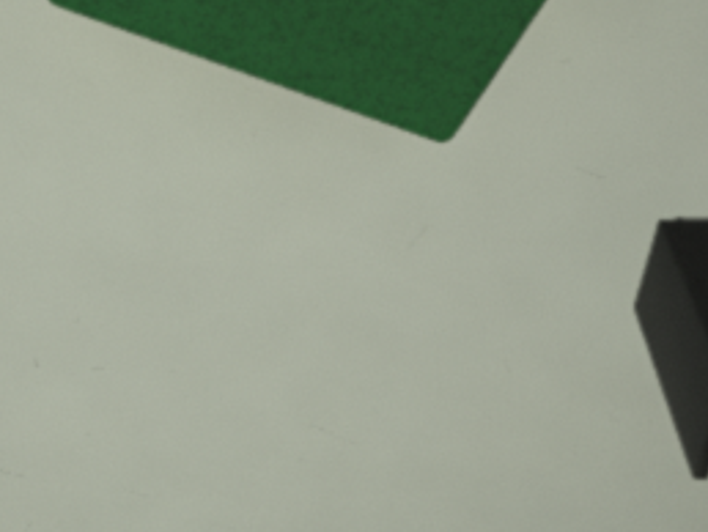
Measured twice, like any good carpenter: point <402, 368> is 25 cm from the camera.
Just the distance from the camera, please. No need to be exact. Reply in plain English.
The camera sees point <402, 368> at a depth of 25 cm.
